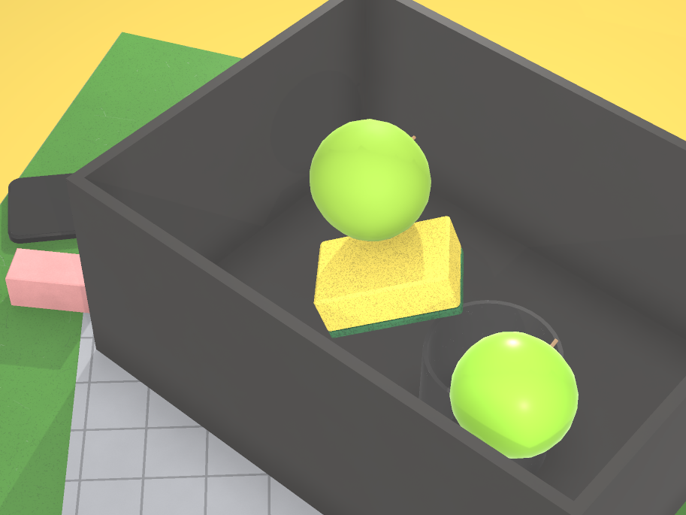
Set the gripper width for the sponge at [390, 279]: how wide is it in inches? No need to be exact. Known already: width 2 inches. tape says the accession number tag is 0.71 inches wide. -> 2
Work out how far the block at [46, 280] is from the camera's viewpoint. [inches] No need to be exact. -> 37
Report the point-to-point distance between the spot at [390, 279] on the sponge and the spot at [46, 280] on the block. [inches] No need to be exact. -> 9
